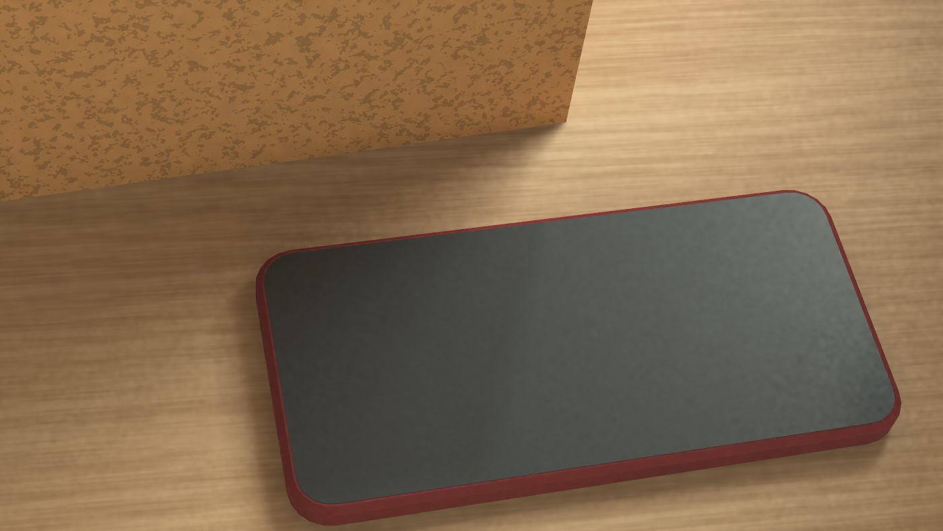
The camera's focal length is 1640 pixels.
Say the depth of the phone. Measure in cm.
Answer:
37.4 centimetres.
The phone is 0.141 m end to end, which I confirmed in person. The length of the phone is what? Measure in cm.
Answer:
14.1 centimetres.
